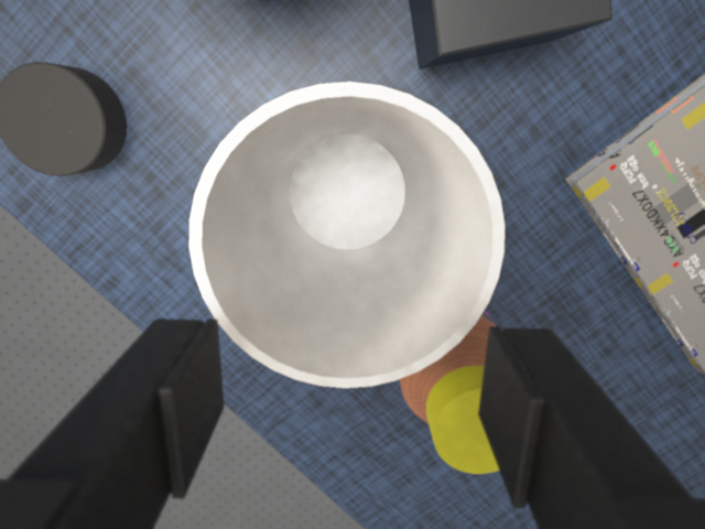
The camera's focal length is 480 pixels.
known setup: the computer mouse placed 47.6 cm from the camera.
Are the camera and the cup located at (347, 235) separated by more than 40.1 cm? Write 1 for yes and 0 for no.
0
